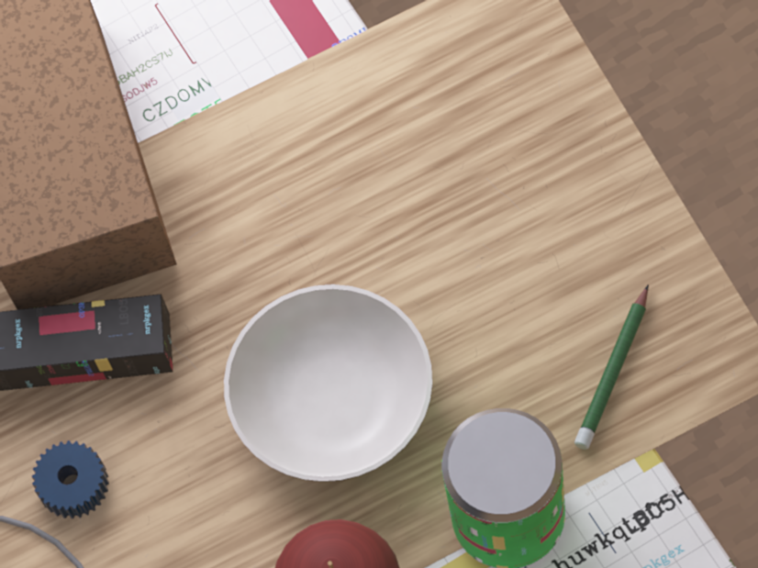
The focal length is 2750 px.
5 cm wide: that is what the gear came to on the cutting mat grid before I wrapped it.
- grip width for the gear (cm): 5
